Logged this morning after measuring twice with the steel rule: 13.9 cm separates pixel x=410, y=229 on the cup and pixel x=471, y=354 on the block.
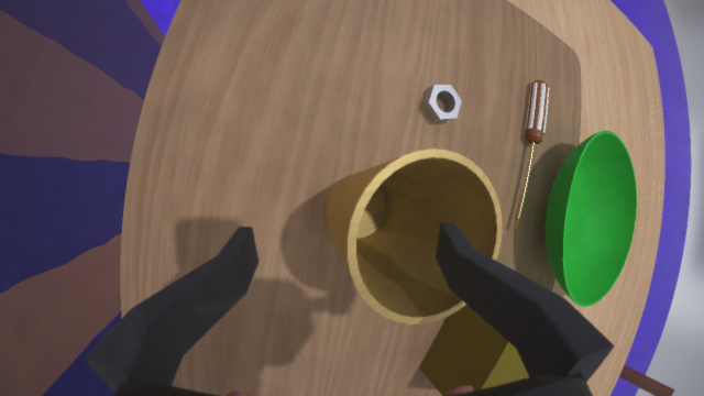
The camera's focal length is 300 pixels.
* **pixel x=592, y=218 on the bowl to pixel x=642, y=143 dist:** 30.4 cm
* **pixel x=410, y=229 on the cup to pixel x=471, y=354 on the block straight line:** 13.9 cm
